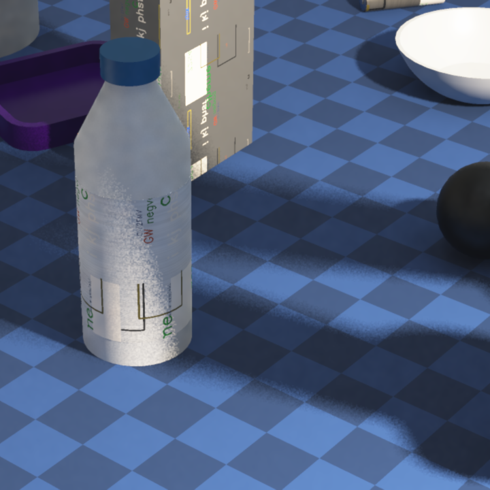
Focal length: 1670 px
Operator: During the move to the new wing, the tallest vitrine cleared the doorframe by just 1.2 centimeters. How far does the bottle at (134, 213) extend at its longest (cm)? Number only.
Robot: 17.7
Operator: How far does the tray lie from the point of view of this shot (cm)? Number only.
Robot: 116.4
